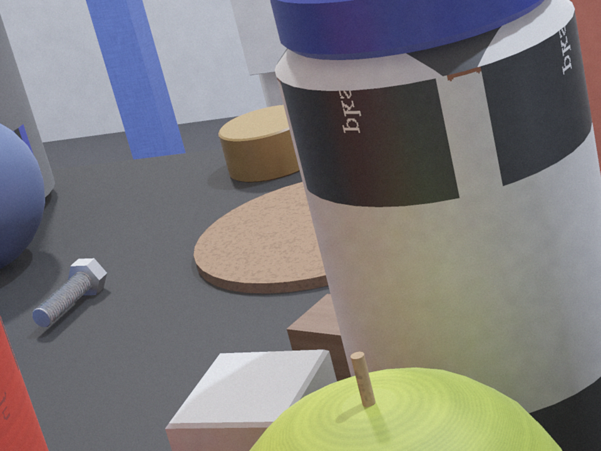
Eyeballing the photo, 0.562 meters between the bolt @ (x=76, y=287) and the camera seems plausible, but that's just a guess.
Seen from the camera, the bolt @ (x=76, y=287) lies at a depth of 0.474 meters.
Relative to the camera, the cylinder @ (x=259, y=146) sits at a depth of 0.548 meters.
